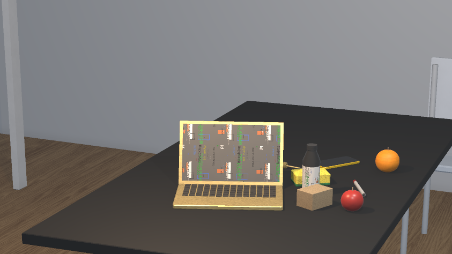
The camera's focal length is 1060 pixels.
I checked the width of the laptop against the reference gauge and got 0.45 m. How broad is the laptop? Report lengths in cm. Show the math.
Physical size = 45.0 cm (your figure)
Answer: 45.0 cm
